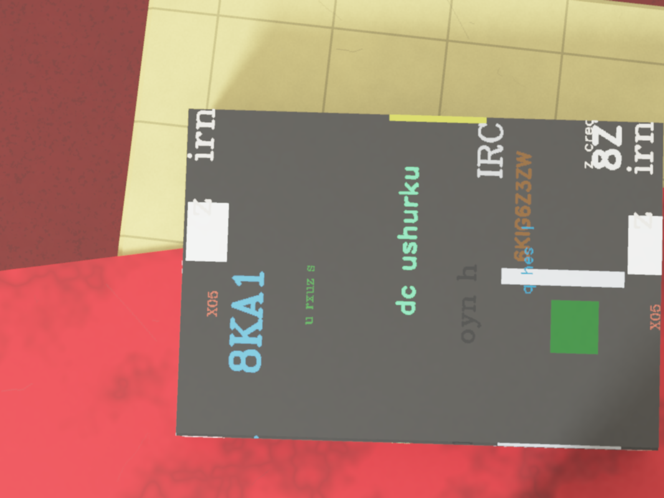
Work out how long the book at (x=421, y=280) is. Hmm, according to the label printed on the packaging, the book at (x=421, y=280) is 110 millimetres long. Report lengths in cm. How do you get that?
Actual size = 11.0 cm (given)
So the length is 11.0 cm.
